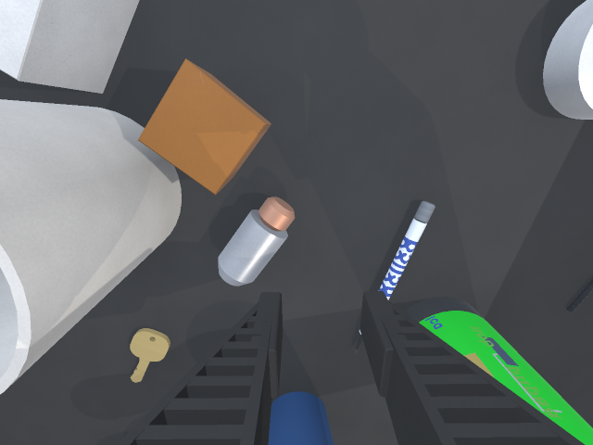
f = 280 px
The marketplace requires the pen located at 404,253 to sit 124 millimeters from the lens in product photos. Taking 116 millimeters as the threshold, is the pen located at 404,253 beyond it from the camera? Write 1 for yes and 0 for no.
1
